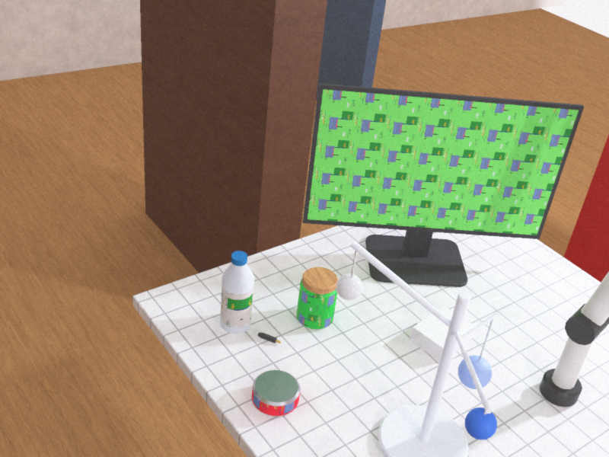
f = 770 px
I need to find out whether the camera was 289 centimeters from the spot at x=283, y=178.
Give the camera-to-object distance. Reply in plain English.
Estimated at 248 centimeters.
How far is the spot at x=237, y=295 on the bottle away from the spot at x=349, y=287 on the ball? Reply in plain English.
That's roughly 31 centimeters.
